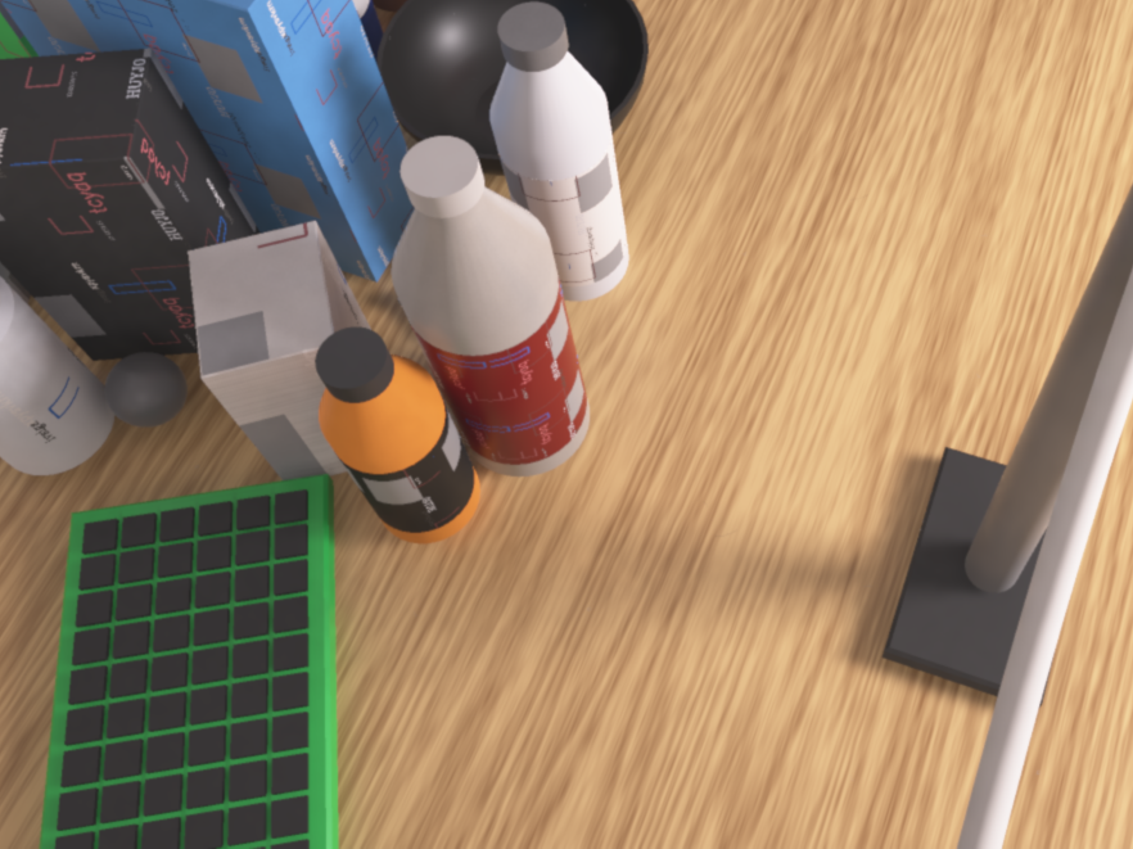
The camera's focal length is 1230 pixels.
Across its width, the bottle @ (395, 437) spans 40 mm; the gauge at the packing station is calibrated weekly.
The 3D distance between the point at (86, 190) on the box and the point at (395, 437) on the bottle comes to 142 mm.
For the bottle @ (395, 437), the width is 40 mm.
